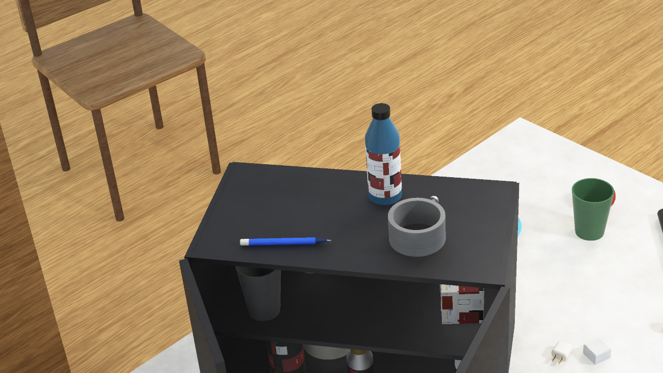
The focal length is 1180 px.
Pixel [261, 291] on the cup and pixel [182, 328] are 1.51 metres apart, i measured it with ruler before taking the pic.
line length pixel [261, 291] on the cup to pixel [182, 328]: 1.51 metres.
